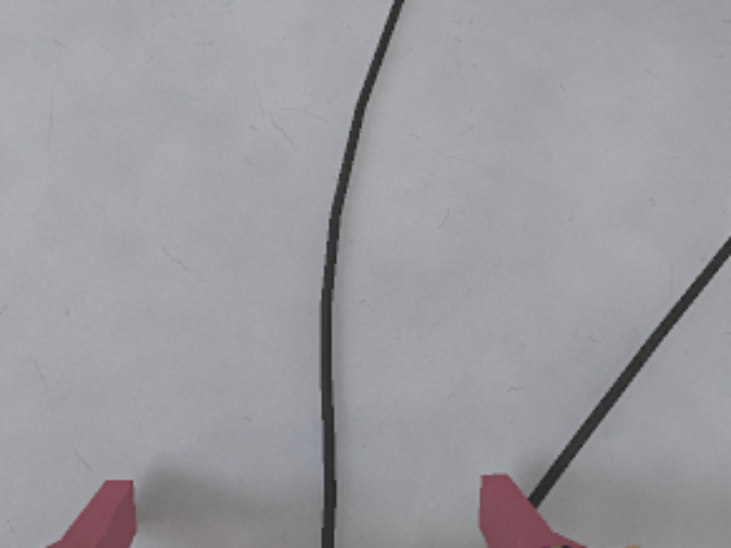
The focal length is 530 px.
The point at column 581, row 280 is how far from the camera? ~17.2 centimetres
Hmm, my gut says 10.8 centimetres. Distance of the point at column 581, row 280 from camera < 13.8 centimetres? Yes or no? no
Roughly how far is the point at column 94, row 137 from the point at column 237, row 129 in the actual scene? ~4.3 centimetres
